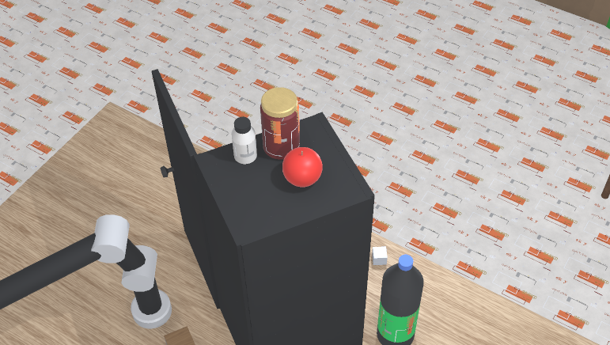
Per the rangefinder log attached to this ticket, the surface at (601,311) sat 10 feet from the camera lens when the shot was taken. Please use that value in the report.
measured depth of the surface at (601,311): 10 feet
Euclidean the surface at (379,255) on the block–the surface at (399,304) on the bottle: 1 foot
